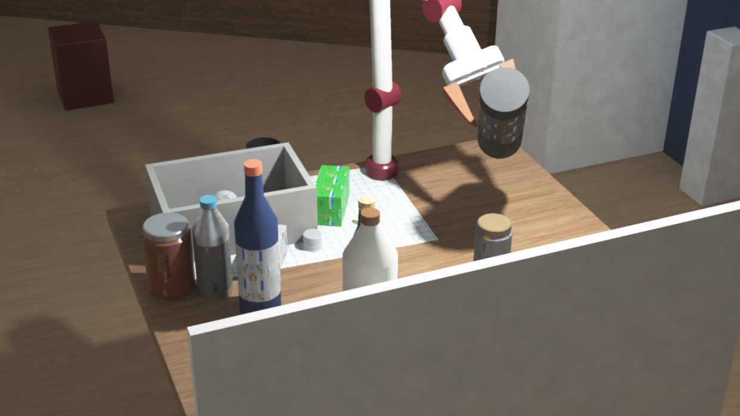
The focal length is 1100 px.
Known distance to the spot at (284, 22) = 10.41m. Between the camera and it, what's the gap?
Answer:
Based on your figure, 10.41m.
